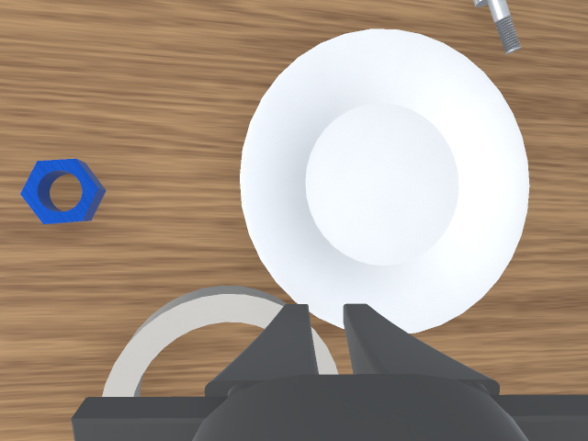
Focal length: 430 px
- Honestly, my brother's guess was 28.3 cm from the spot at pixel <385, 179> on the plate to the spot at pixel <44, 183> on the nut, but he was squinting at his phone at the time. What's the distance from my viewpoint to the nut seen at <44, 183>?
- Roughly 18.1 cm
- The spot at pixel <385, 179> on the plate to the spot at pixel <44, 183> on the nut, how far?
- Roughly 15.2 cm
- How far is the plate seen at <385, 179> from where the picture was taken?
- Roughly 21.3 cm
